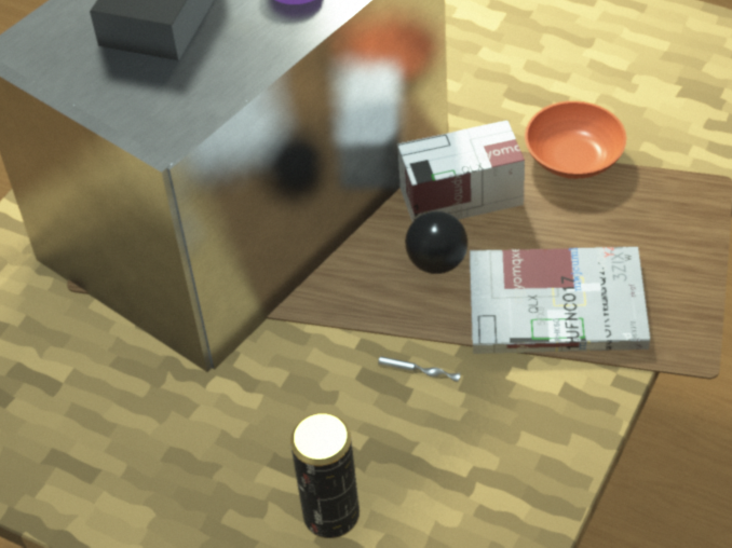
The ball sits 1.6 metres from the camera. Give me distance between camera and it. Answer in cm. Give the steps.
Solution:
Distance ≈ 160.0 cm (your figure)
There's nothing to calculate: the depth is 160.0 cm.
